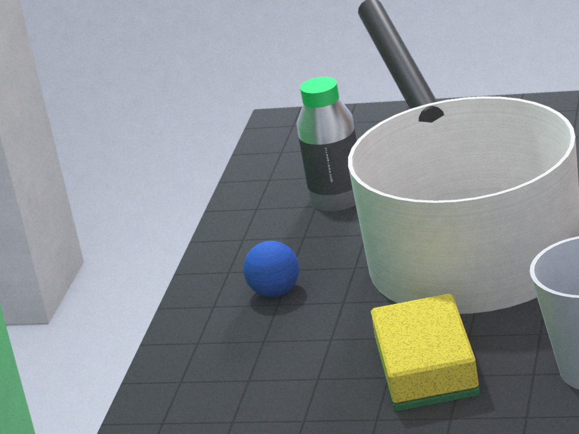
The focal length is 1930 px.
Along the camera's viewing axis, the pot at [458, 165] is 1.5 m out.
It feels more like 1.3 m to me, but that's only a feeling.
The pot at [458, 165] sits 1.5 m from the camera.
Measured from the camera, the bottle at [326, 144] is 1.6 m away.
